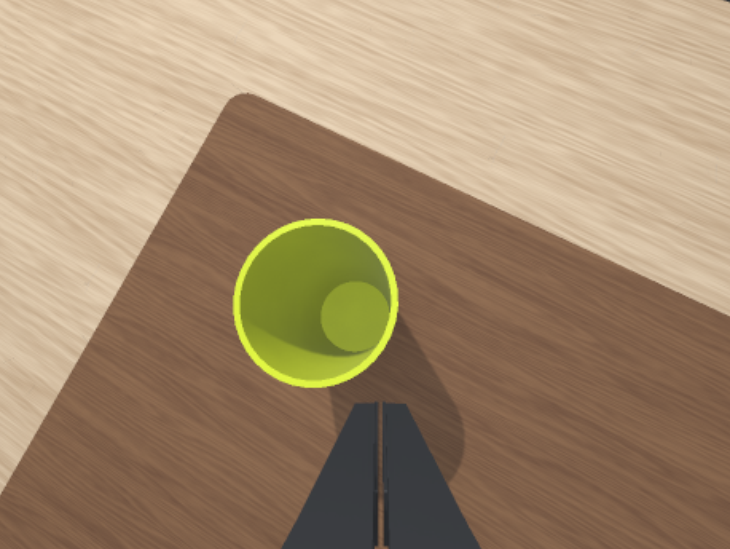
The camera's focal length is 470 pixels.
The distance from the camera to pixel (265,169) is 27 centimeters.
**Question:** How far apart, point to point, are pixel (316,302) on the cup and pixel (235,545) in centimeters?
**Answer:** Roughly 13.2 centimeters.

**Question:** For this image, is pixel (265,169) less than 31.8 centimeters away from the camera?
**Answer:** Yes.

